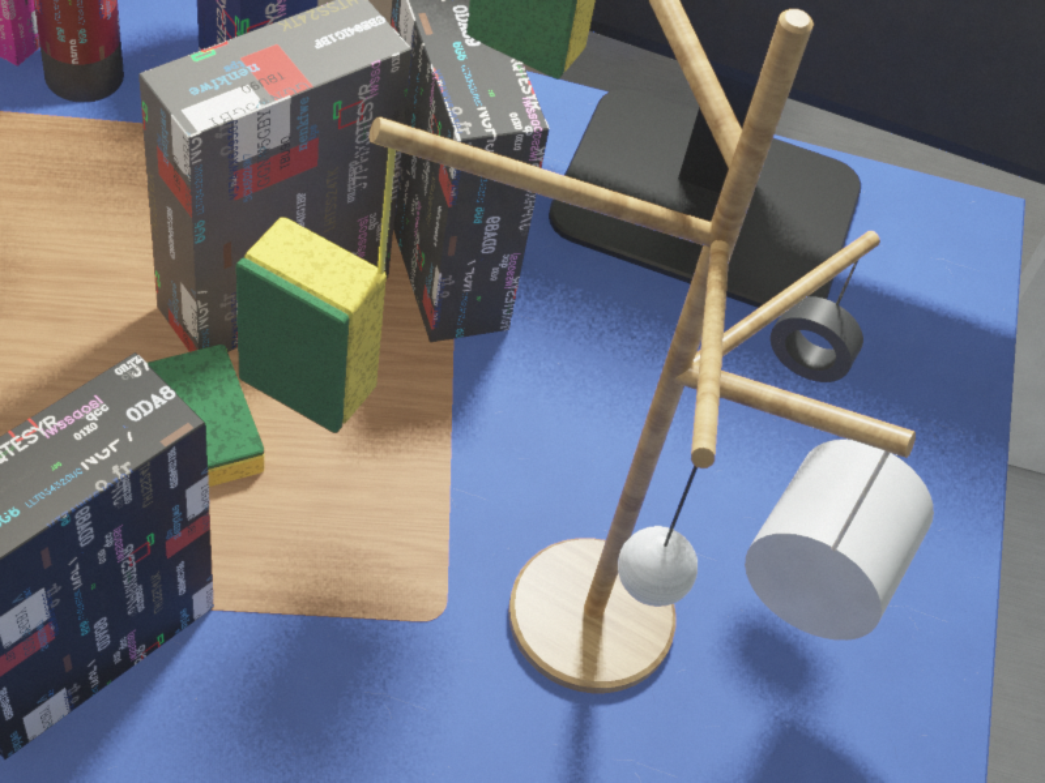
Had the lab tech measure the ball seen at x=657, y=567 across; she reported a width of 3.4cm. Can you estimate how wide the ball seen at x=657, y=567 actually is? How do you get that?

Real size = 3.4 cm, as given
Answer: 3.4 cm
